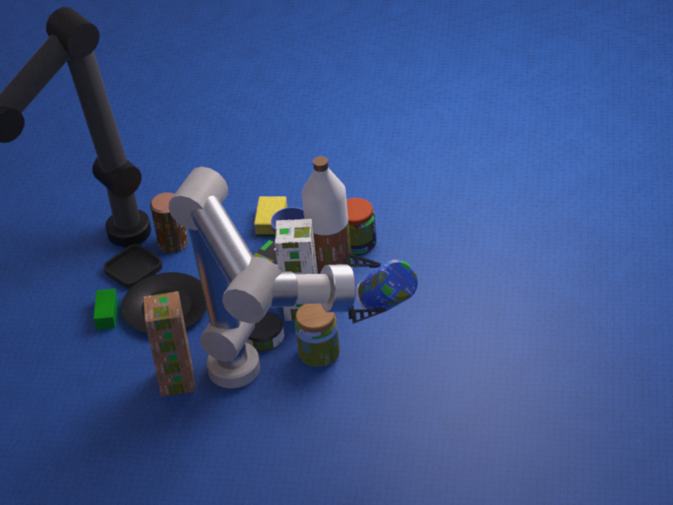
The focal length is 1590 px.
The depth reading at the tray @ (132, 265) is 3.4 m.
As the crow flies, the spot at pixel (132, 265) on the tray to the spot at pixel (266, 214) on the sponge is 0.31 m.
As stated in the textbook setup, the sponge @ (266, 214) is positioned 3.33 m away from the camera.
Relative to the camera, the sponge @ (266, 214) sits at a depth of 3.33 m.
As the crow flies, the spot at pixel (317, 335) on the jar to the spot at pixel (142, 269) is 0.49 m.
